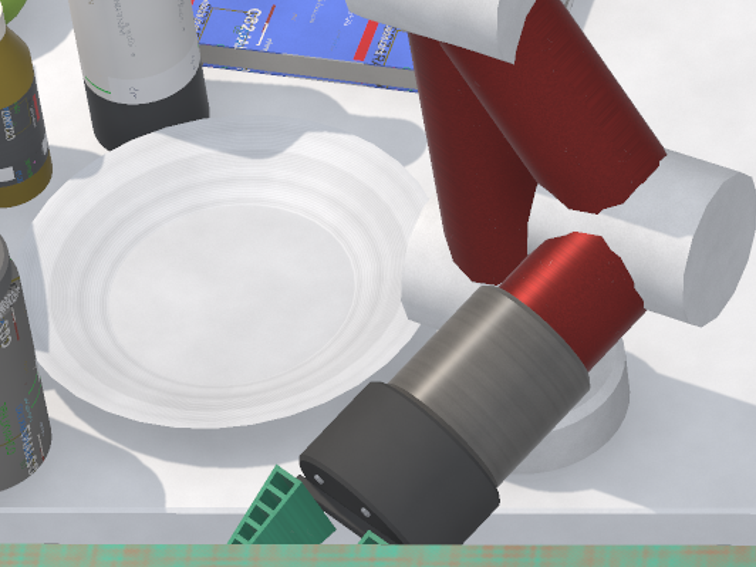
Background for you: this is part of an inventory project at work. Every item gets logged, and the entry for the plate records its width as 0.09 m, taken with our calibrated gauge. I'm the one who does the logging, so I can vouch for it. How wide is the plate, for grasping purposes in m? The width across the plate works out to 0.09 m.
